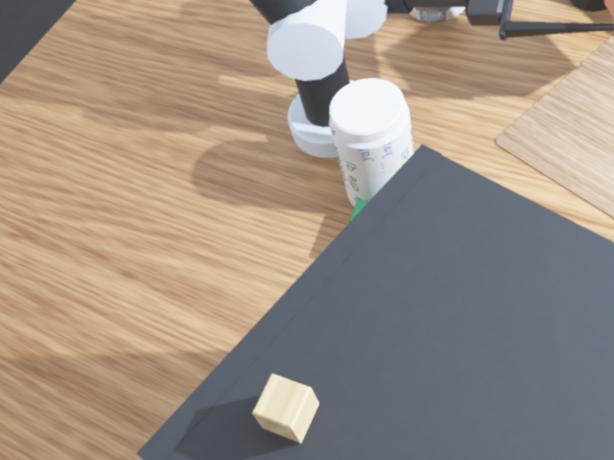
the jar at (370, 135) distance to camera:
77.1 centimeters
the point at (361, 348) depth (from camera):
45.3 centimeters
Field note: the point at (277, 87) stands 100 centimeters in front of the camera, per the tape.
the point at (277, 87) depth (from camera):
100 centimeters
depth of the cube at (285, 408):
39.9 centimeters
